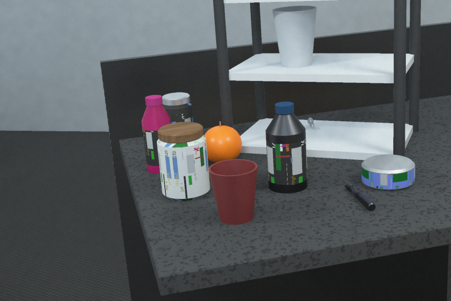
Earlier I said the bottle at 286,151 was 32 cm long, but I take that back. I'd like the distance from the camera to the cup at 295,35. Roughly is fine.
126 cm
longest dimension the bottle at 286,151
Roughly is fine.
15 cm
